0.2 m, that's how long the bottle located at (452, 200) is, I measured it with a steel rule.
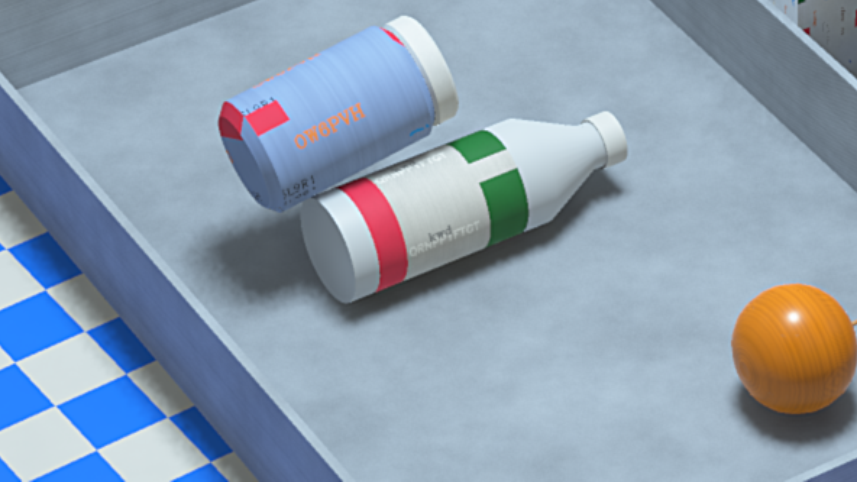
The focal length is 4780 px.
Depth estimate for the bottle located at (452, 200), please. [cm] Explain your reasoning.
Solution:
Real size = 20.0 cm, as given
Opposite edges: (310, 257), (623, 132)
Size in the image = sqrt((623 - 310)^2 + (257 - 132)^2) = 337 px
Distance from the camera = focal length * real size / size in the image = 4780 * 20.0 / 337 = 283.7 cm
